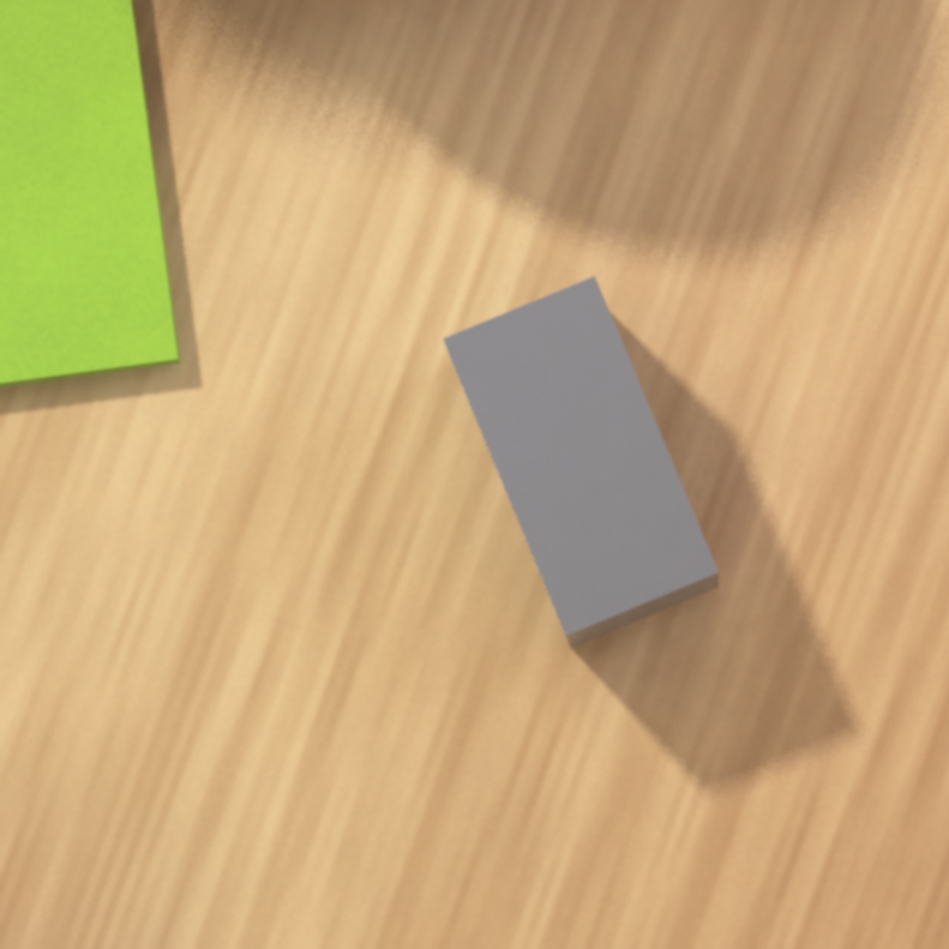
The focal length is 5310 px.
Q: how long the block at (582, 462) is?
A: 4.3 centimeters
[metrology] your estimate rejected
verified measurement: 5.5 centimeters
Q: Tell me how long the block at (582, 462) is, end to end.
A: 5.5 centimeters
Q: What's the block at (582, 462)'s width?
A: 2.7 centimeters
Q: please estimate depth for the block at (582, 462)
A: 87.1 centimeters
